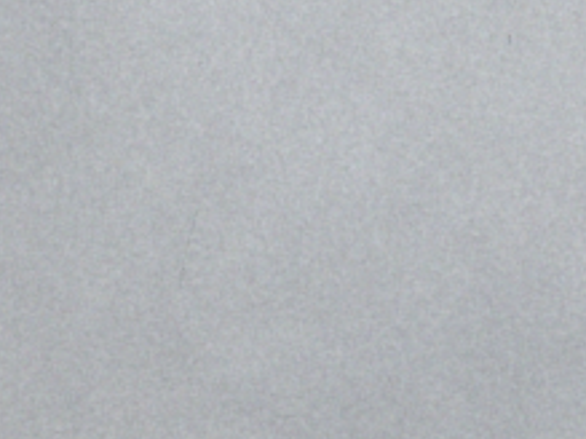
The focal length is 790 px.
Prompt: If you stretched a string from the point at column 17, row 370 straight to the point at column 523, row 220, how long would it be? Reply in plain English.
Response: It's about 12.7 cm.

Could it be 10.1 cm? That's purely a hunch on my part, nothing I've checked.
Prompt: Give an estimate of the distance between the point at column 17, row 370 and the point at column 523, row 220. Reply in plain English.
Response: The distance is about 12.7 cm.

